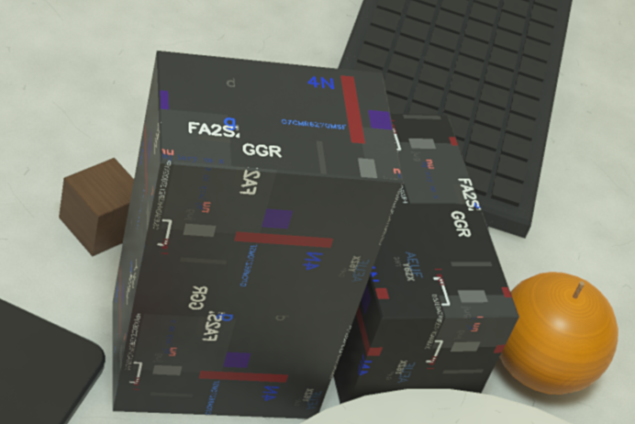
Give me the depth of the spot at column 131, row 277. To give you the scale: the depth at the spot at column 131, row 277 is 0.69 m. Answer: Depth: 0.69 m.
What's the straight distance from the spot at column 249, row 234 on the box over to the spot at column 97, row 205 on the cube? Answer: Straight line: 0.168 m.
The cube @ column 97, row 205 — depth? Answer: 0.786 m from the camera.
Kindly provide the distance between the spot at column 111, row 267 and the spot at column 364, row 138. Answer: Straight line: 0.22 m.
